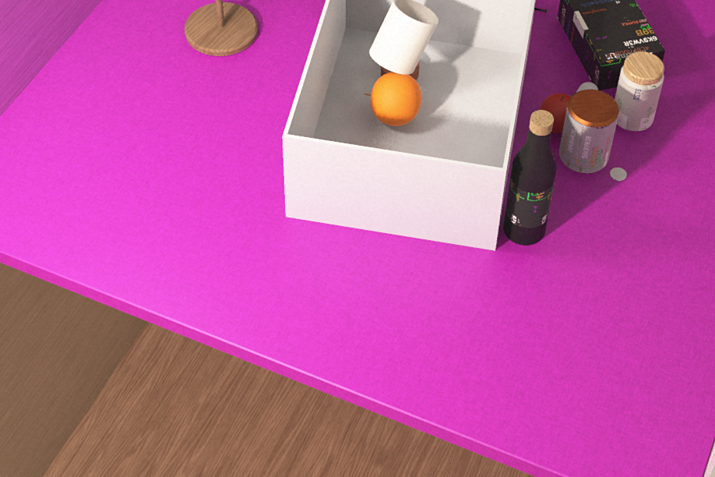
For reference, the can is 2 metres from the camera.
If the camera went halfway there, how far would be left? 1 metre.
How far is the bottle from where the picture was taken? Around 1.88 metres.
